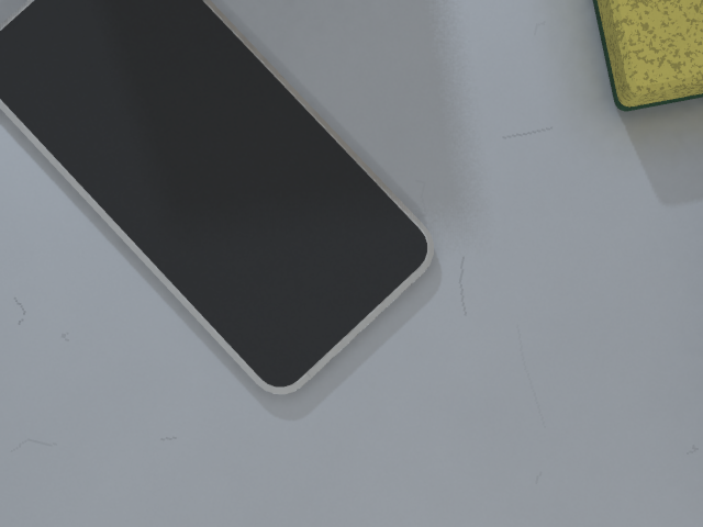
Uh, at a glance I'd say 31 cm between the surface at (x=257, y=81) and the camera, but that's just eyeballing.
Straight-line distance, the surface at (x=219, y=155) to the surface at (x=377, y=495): 11 cm.
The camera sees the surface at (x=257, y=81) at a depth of 53 cm.
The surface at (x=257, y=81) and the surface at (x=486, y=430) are 13 cm apart.
